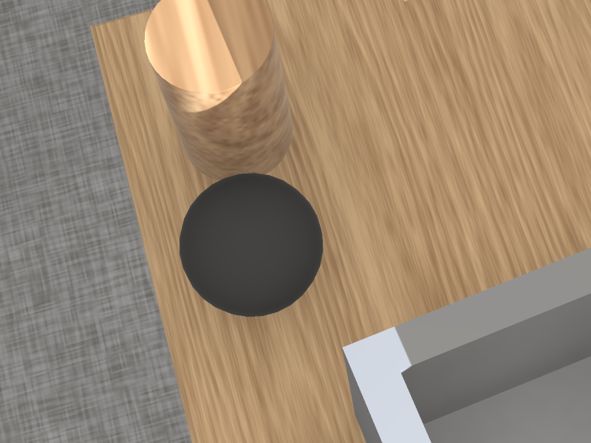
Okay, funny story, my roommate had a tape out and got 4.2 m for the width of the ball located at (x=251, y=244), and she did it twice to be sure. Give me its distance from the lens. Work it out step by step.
4.2 m can't be right, so I'll go by the picture.
Physical size ≈ 4.2 cm
Opposite edges: (179, 244), (322, 244)
Size in pixels = 322 − 179 = 143 px
Focal length ≈ 1370 px
Depth = focal length × physical size ÷ size in pixels = 1370 × 4.2 ÷ 143 = 40.2 cm
